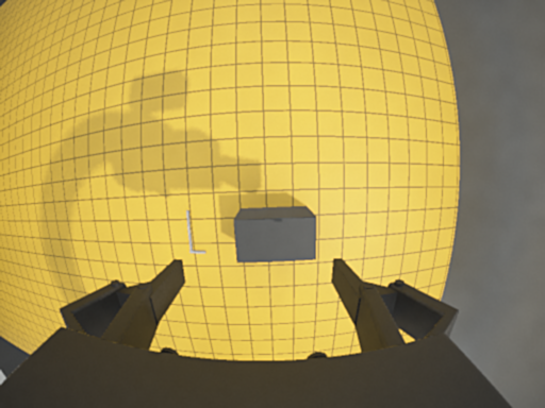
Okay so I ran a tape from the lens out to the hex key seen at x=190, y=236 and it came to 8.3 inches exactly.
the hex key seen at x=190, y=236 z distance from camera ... 8.3 inches
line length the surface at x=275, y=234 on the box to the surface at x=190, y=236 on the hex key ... 3.5 inches
